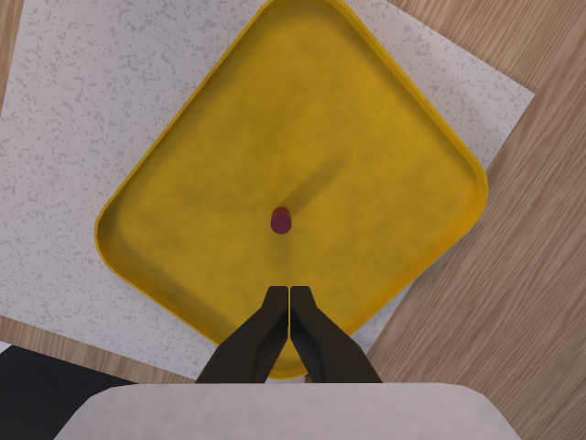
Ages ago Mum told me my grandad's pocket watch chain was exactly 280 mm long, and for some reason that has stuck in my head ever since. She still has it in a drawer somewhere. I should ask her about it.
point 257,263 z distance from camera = 274 mm
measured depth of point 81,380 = 535 mm
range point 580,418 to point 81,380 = 806 mm
